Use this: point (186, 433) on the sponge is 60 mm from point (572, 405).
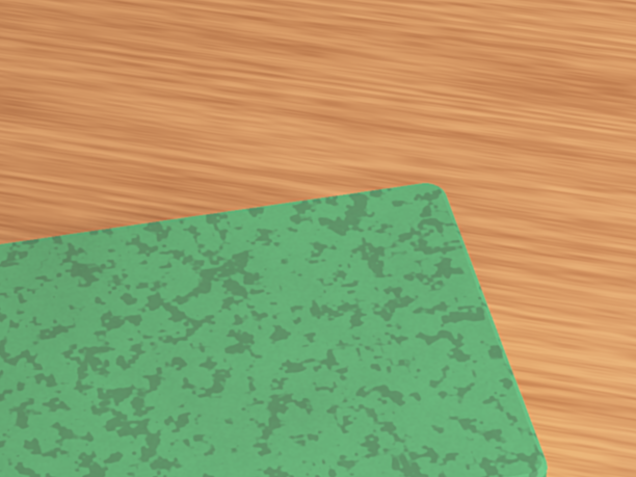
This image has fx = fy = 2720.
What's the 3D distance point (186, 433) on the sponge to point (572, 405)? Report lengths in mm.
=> 60
